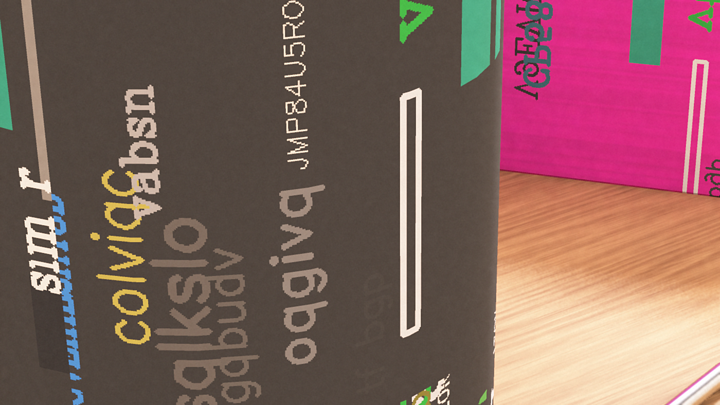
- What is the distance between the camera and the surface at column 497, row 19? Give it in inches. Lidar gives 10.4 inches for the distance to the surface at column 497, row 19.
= 10.4
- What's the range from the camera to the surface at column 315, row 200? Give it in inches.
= 9.5
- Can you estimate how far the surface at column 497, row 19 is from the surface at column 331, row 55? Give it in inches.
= 1.7
